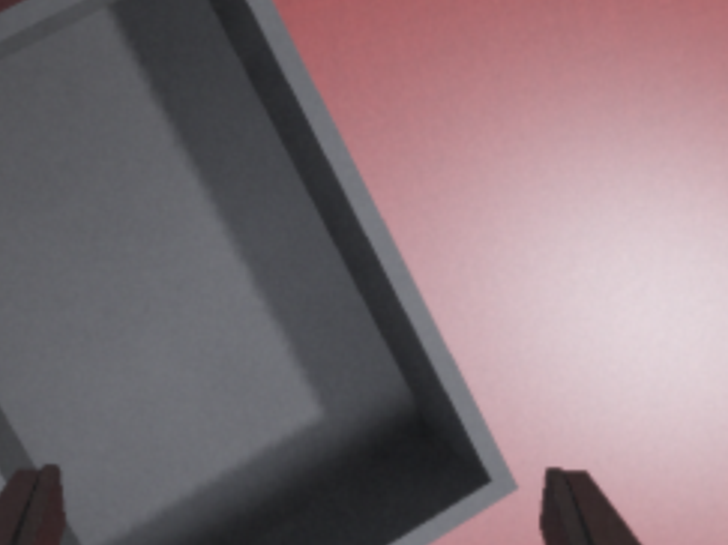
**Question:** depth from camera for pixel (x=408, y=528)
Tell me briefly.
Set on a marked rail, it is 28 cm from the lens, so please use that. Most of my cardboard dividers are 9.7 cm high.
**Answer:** The depth of pixel (x=408, y=528) is 28 cm.

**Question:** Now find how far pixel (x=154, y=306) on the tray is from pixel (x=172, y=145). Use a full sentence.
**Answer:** Taking depth into account, pixel (x=154, y=306) on the tray and pixel (x=172, y=145) are 4.5 cm apart.

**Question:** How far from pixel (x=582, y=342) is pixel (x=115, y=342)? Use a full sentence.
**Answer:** Taking depth into account, pixel (x=115, y=342) and pixel (x=582, y=342) are 14.1 cm apart.

